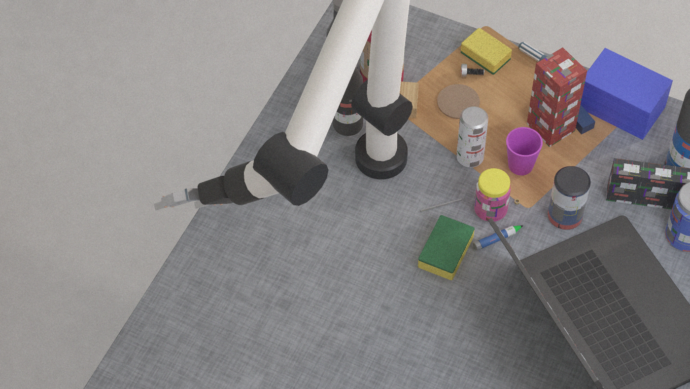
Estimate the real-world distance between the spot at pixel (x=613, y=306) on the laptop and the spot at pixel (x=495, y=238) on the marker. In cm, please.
25 cm
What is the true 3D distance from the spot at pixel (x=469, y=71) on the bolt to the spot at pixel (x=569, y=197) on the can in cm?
41 cm
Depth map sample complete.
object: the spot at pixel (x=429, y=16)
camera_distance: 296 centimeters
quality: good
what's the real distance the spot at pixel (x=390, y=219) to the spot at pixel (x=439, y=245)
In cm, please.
12 cm
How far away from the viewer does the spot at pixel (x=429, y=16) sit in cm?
296 cm
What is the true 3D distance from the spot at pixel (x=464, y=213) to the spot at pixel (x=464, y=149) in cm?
12 cm
